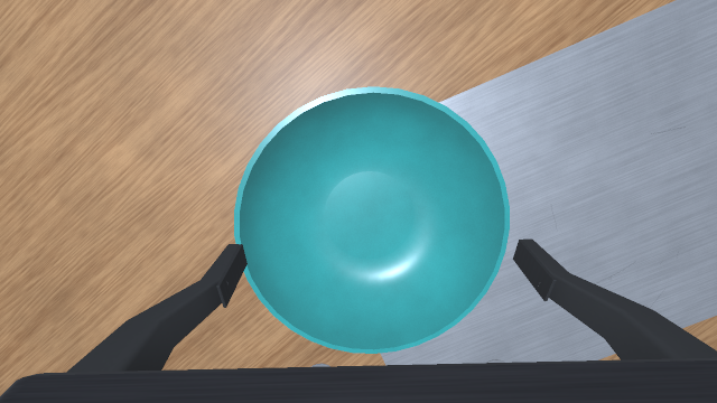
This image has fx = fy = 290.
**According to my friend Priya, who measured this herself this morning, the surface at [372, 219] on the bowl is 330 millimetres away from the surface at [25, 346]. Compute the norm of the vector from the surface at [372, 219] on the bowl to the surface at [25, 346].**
330 millimetres.

